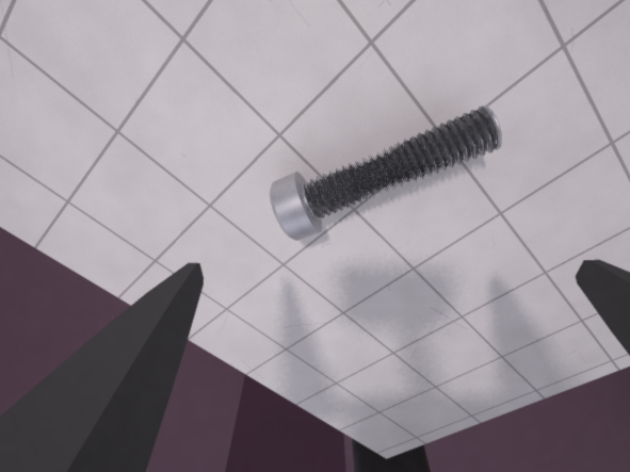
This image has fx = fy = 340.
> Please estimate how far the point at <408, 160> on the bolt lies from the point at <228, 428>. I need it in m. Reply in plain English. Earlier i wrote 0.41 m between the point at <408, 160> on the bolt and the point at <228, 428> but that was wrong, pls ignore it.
A string stretched from the point at <408, 160> on the bolt to the point at <228, 428> would measure 2.291 m.
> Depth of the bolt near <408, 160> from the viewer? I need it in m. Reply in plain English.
Seen from the camera, the bolt near <408, 160> lies at a depth of 0.144 m.
